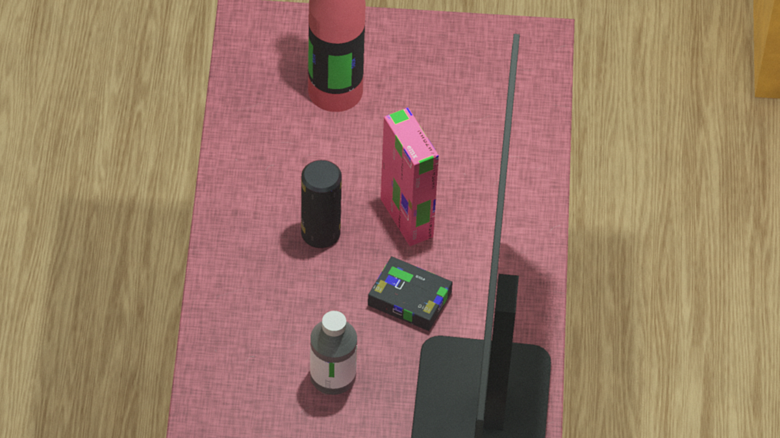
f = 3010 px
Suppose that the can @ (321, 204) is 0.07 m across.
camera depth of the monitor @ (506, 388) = 5.08 m
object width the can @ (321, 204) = 0.07 m
